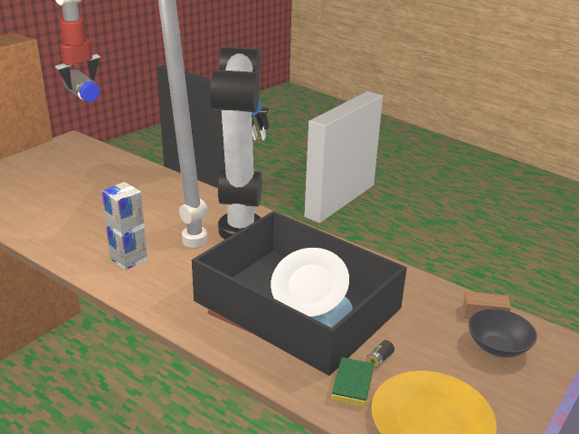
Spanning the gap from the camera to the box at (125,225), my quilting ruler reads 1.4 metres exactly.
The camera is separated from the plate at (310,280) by 1.29 metres.
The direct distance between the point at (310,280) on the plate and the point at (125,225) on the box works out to 0.41 metres.
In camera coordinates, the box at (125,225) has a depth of 1.4 metres.
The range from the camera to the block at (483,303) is 1.32 metres.
